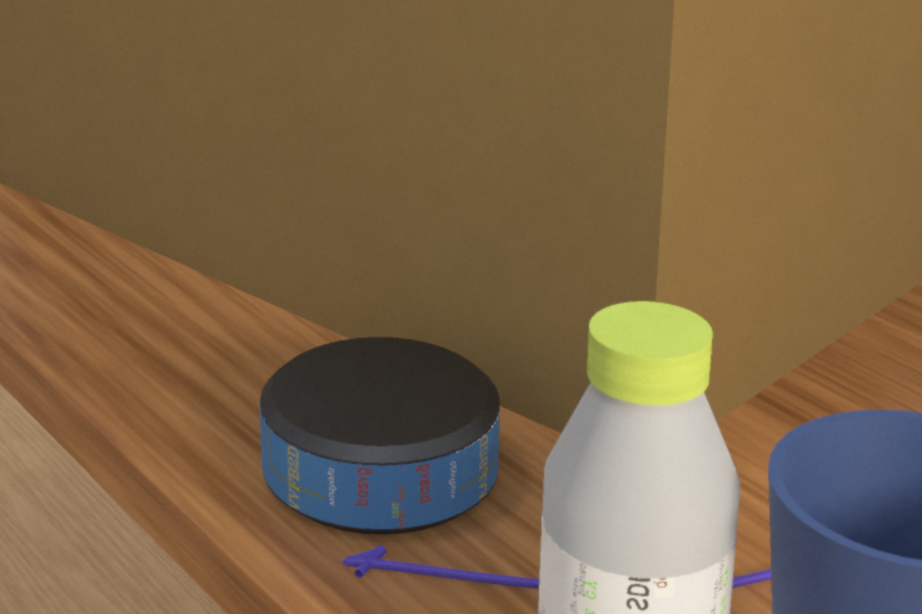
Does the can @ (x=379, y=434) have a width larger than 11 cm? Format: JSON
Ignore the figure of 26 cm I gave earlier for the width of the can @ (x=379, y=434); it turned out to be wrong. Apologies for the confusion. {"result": false}
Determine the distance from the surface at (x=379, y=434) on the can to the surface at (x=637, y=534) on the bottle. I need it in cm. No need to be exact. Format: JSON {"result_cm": 17}
